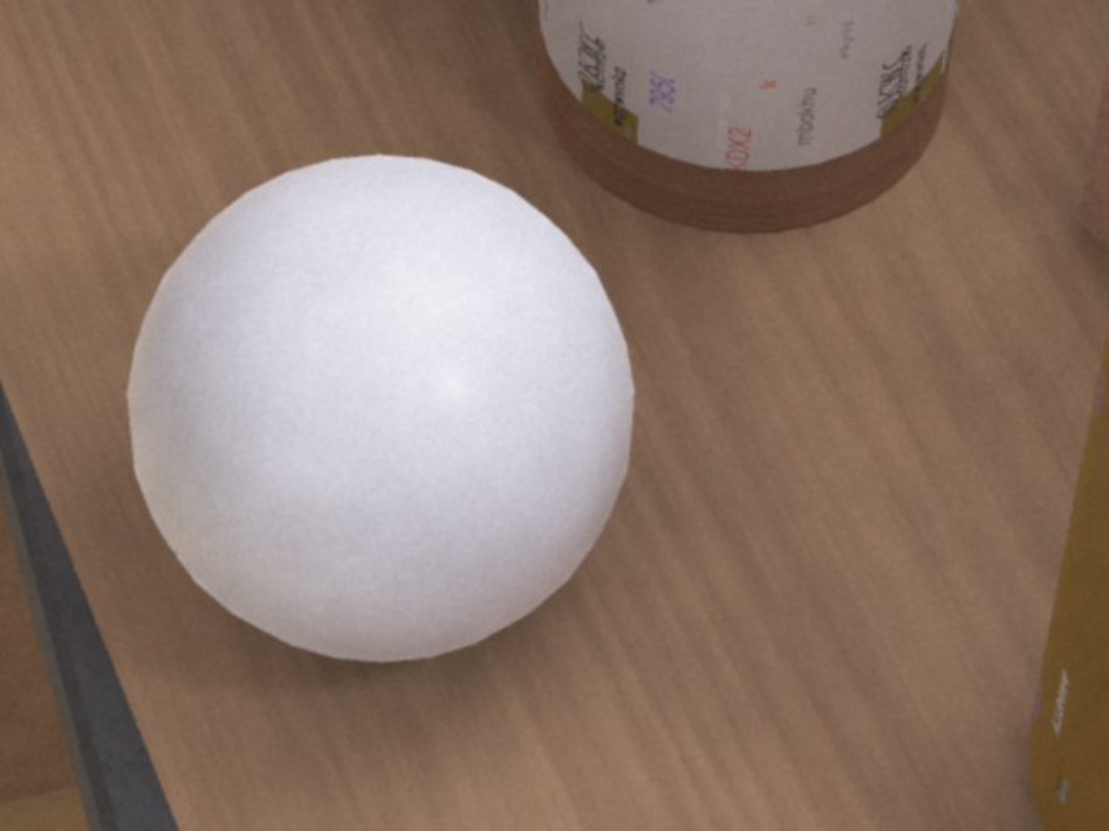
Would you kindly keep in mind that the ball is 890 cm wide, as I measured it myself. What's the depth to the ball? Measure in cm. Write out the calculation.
890 cm can't be right, so I'll go by the picture.
Actual size ≈ 6.5 cm
Edges: (155, 294), (606, 520)
Apparent size = √((606 - 155)² + (520 - 294)²) = 504 px
Focal length ≈ 4620 px
Distance = focal length × actual size / apparent size = 4620 × 6.5 / 504 = 59.6 cm
